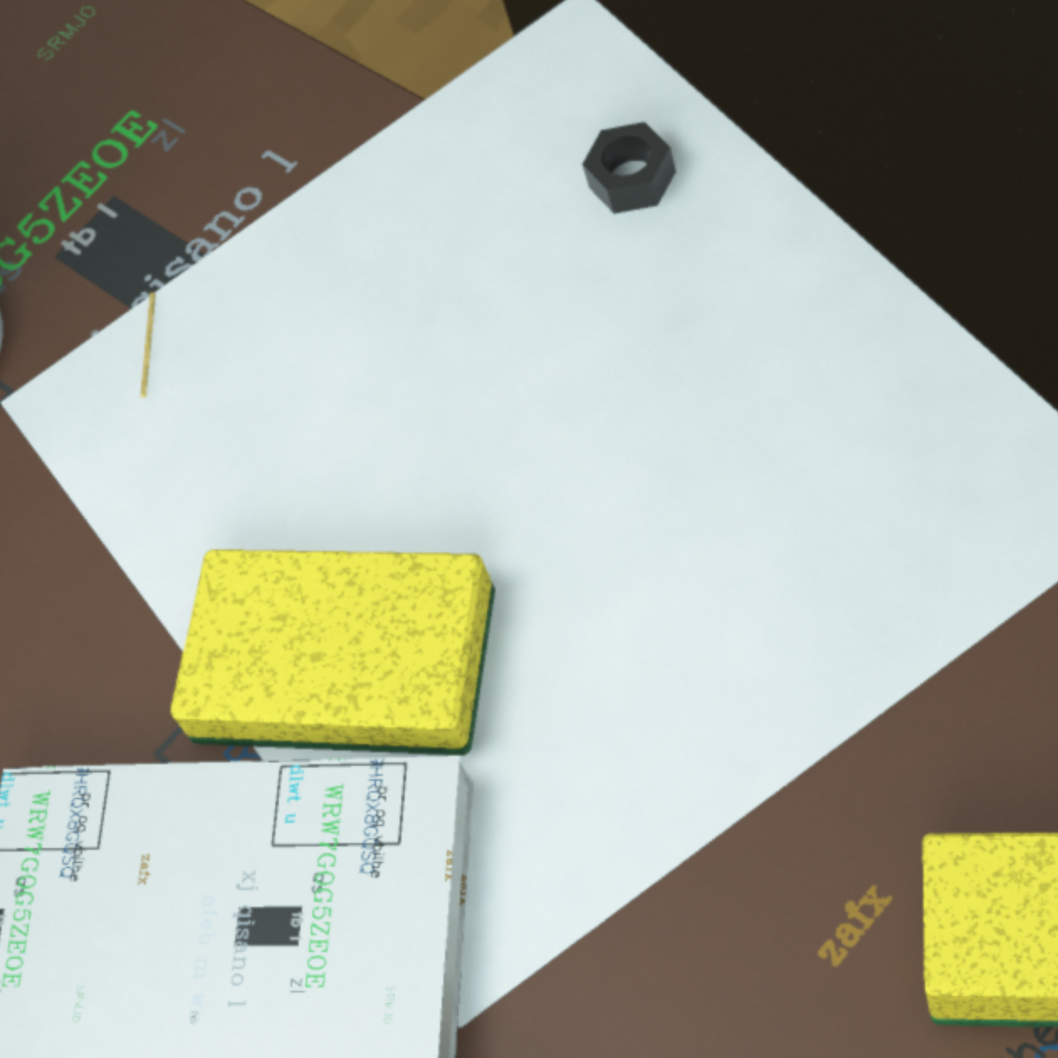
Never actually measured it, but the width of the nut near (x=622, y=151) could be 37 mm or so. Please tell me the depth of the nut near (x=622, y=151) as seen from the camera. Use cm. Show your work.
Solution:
True span ≈ 3.6 cm
Edge pixels: (586, 176), (672, 159)
Span in pixels = √((672 − 586)² + (176 − 159)²) = 88 px
Focal length ≈ 2470 px
Depth = focal length × true span ÷ span in pixels = 2470 × 3.6 ÷ 88 = 101.0 cm
